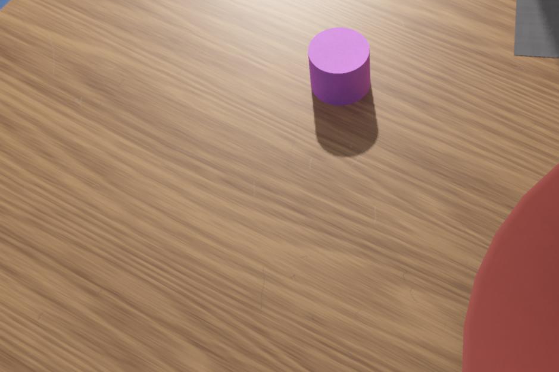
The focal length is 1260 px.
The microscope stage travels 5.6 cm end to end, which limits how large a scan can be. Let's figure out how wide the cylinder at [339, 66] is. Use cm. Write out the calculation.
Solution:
Distance ≈ 50.2 cm
Edge pixels: (309, 67), (369, 65)
Span in pixels = √((369 - 309)² + (67 - 65)²) = 60 px
True span = distance · span in pixels / focal length = 50.2 · 60 / 1260 = 2.4 cm
